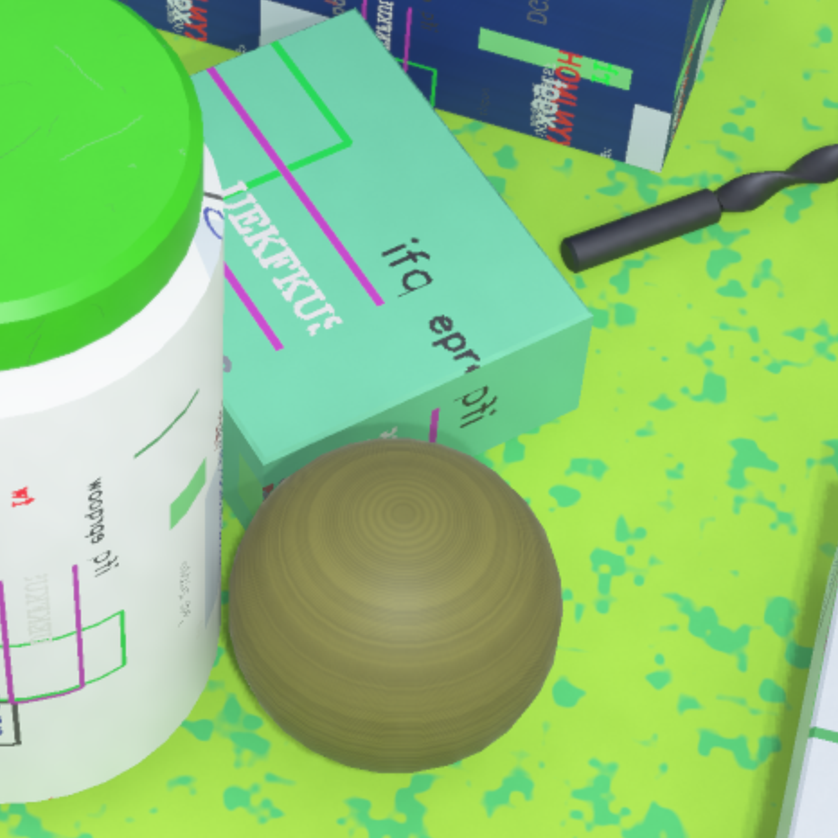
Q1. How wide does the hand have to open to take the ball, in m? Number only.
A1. 0.055

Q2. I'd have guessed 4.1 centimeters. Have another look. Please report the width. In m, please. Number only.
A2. 0.055

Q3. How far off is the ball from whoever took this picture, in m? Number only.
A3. 0.496

